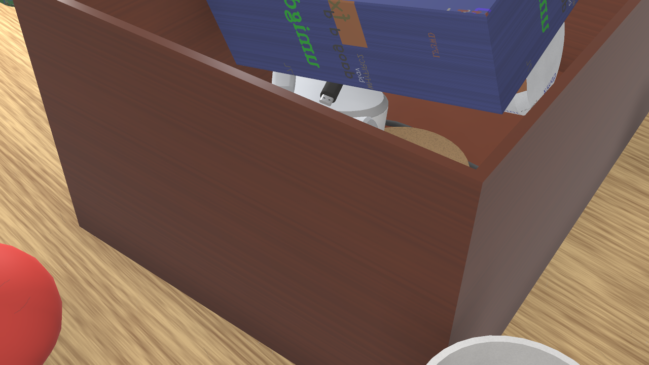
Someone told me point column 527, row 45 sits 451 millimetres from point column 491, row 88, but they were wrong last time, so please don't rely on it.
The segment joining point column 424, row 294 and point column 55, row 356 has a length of 216 millimetres.
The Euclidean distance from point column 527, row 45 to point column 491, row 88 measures 35 millimetres.
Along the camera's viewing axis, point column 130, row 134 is 352 millimetres out.
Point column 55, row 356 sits 377 millimetres from the camera.
